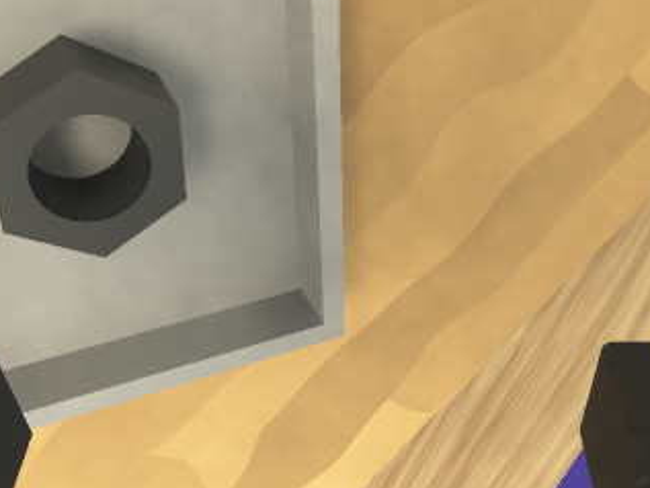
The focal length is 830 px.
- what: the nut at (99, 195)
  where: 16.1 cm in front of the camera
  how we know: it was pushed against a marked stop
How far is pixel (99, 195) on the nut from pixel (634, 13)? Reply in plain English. Between pixel (99, 195) on the nut and pixel (634, 13), the distance is 13.5 cm.
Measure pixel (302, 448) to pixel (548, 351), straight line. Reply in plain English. The 3D distance between pixel (302, 448) and pixel (548, 351) comes to 8.5 cm.
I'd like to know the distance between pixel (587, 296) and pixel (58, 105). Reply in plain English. In the real scene, pixel (587, 296) and pixel (58, 105) are separated by 17.6 cm, point to point.
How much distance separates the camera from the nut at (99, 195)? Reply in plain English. The nut at (99, 195) is at a depth of 16.1 cm.
